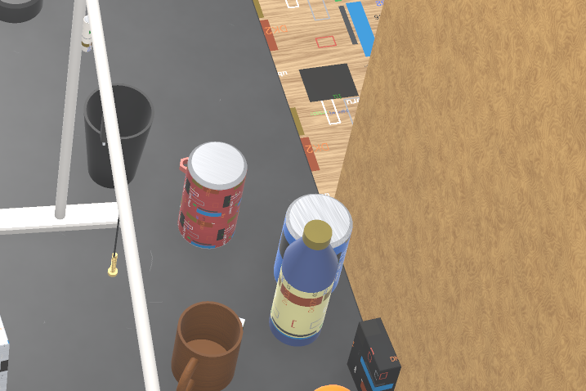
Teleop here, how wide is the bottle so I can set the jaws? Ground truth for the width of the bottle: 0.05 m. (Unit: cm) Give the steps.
Physical size = 5.0 cm (as stated)
There's nothing to calculate: the width is 5.0 cm.
